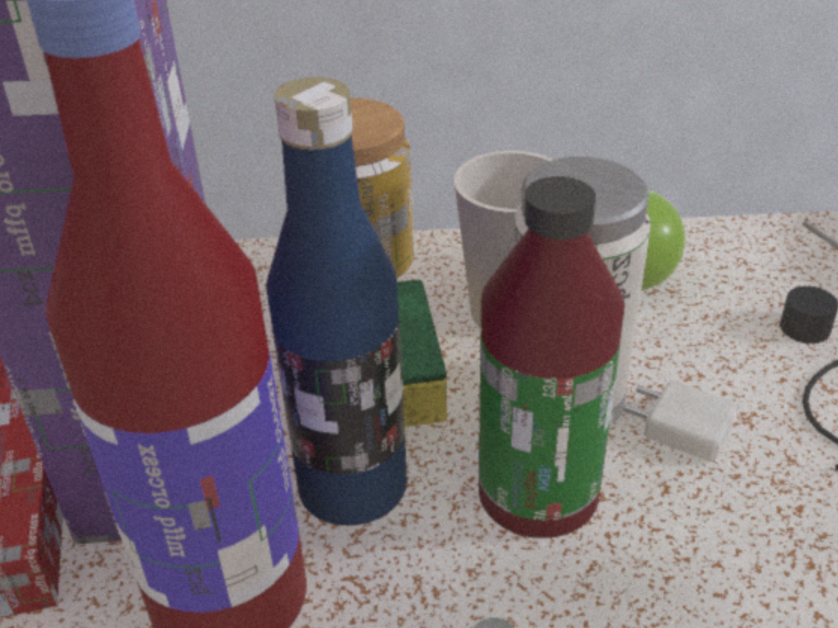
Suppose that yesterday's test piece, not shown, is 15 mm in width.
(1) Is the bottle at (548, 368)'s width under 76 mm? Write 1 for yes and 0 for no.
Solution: 1
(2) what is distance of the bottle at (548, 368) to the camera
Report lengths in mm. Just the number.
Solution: 429
